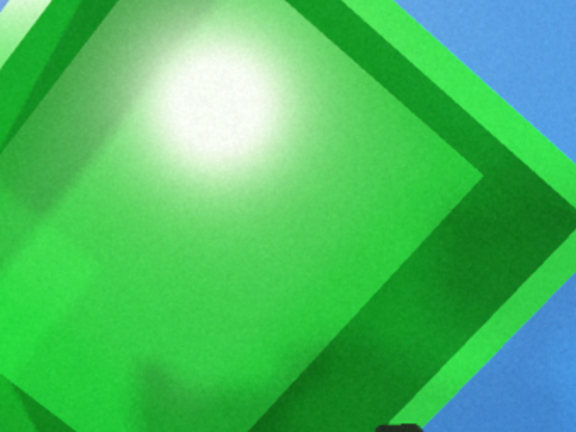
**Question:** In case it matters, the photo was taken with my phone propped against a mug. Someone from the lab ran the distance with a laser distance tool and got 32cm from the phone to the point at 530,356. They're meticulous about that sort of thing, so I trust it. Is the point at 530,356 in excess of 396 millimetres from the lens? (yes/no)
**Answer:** no

